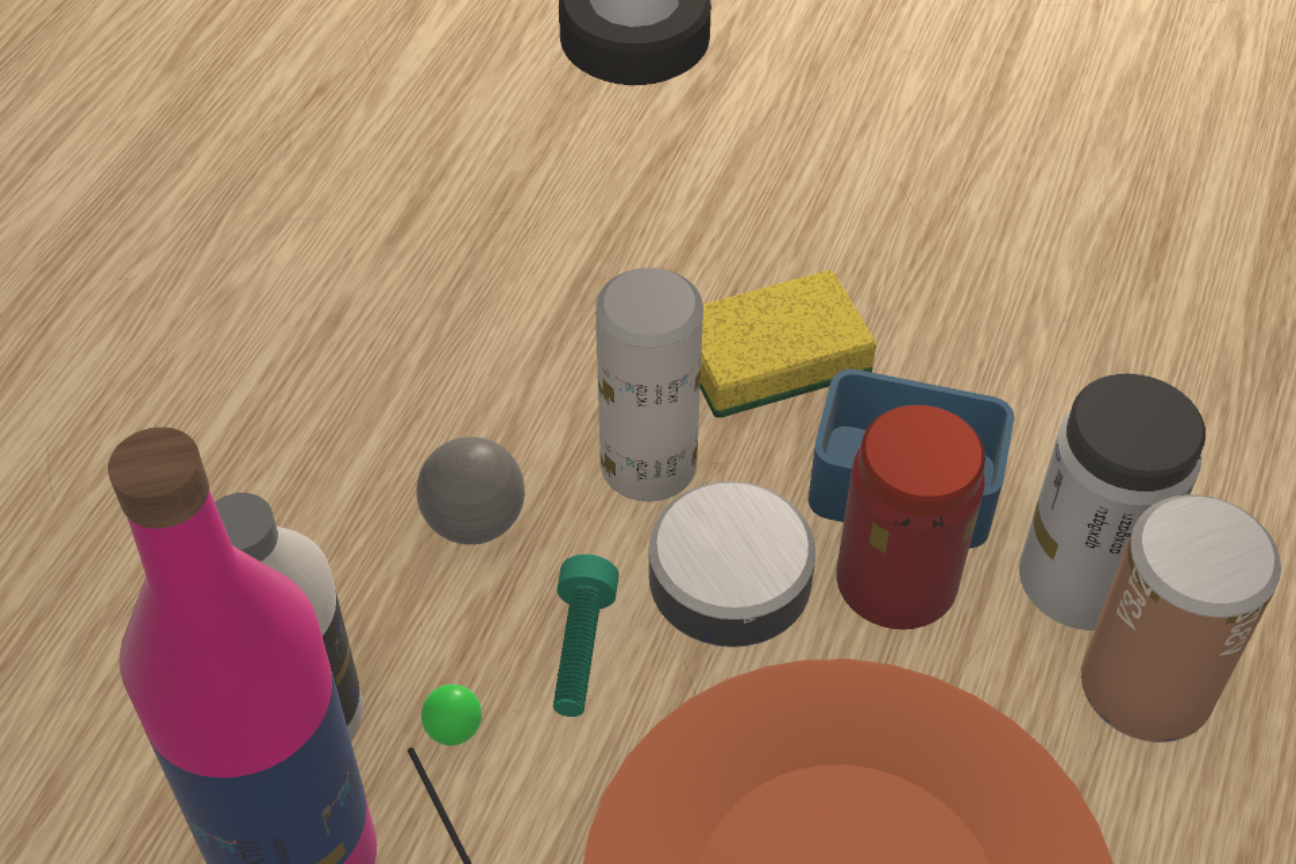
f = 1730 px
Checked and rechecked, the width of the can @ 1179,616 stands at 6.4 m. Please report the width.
It looks closer to 6.4 cm, so I'd double-check that 6.4 m.
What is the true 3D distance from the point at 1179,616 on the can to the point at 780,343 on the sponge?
~29.6 cm.
